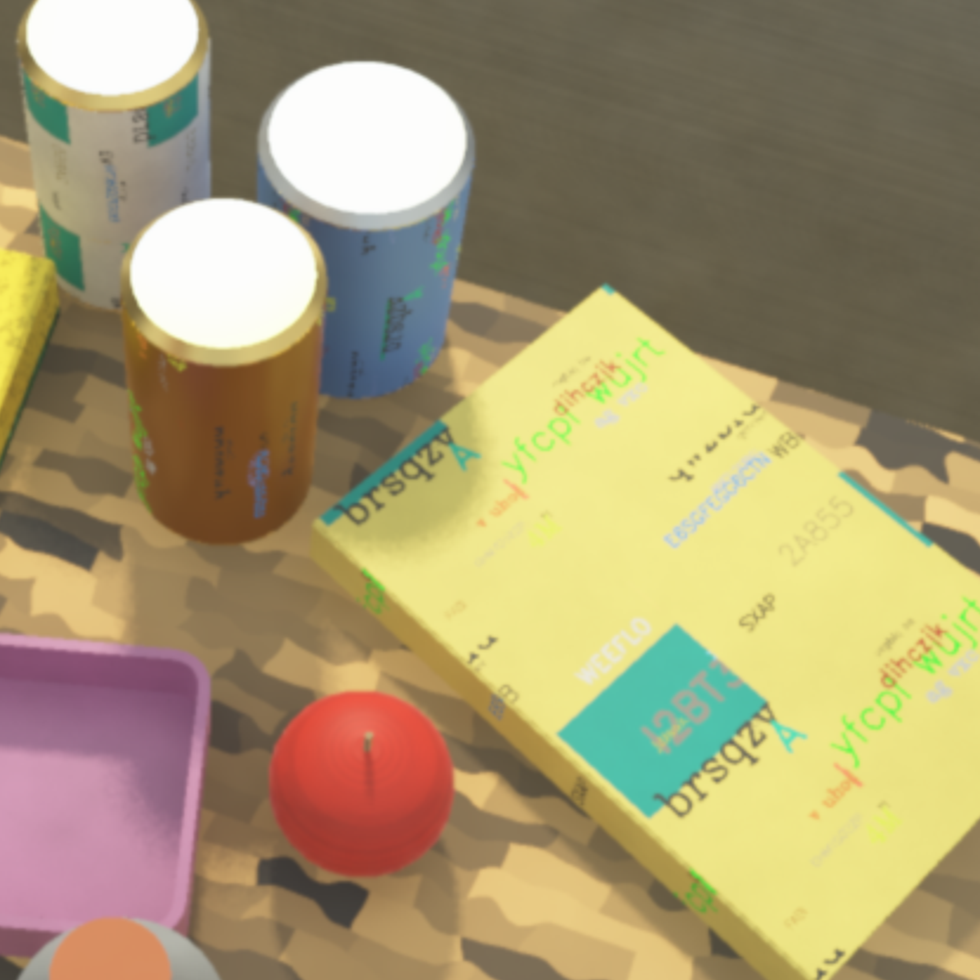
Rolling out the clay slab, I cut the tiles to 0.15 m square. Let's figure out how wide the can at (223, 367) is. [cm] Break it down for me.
Distance from the camera: about 64.4 cm
Edge pixels: (126, 371), (319, 371)
Span in the image = 319 - 126 = 193 px
Focal length: about 1970 px
Physical span = distance from the camera * span in the image / focal length = 64.4 * 193 / 1970 = 6.3 cm
